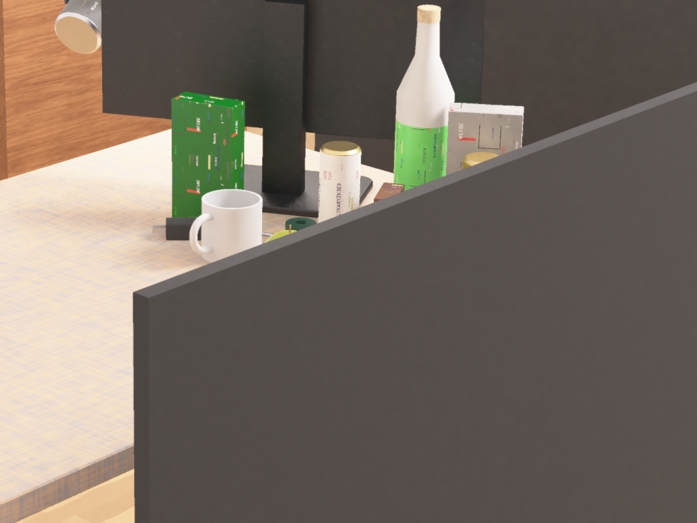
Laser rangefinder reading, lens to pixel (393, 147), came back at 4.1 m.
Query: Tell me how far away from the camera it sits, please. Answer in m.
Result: 4.1 m.
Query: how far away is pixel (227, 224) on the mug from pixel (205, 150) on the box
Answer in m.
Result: Around 0.2 m.
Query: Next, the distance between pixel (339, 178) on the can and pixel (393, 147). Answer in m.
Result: Around 0.8 m.
